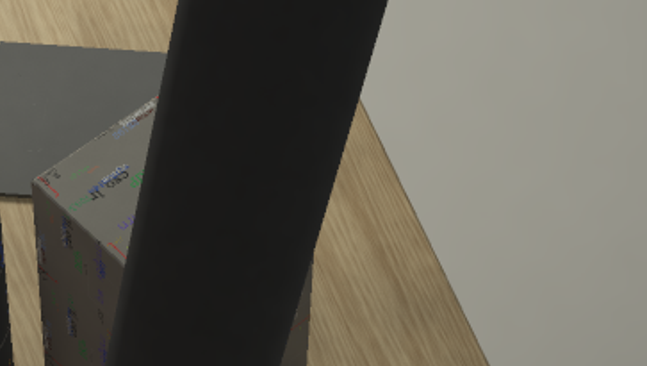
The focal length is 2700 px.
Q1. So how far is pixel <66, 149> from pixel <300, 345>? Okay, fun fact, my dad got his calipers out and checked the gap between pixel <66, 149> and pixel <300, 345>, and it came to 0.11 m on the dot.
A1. 0.11 m

